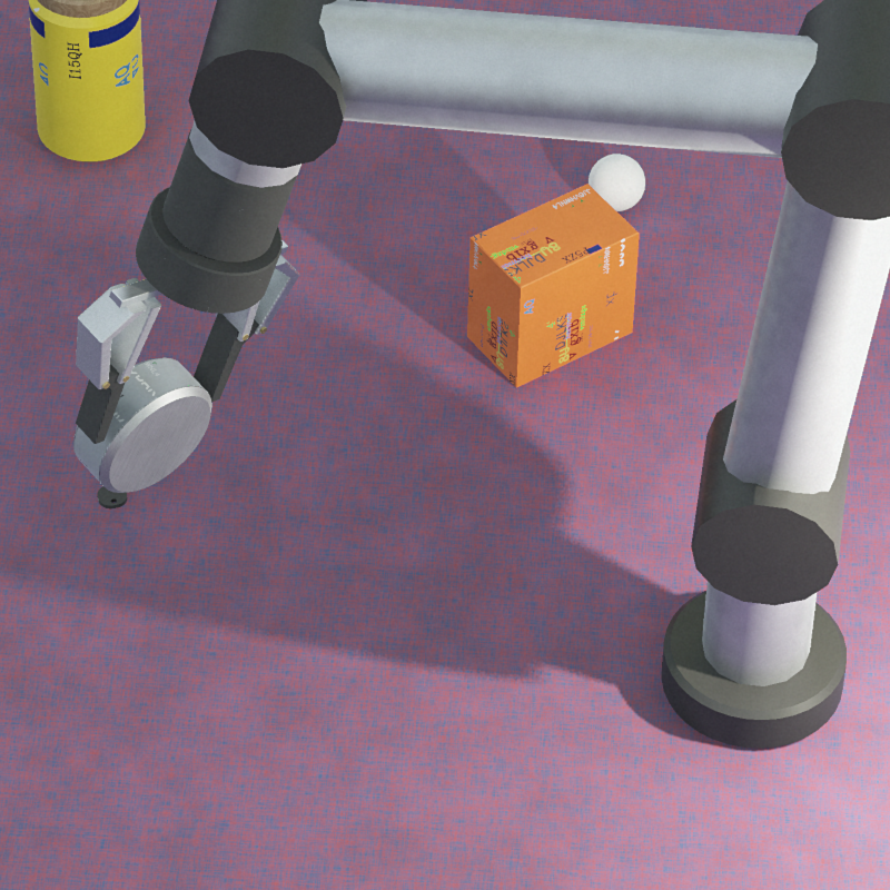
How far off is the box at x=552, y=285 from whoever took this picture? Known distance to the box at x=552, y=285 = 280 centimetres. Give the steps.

Distance from the camera = 280.0 cm, as given
No estimate is needed, so the answer is 280.0 cm.
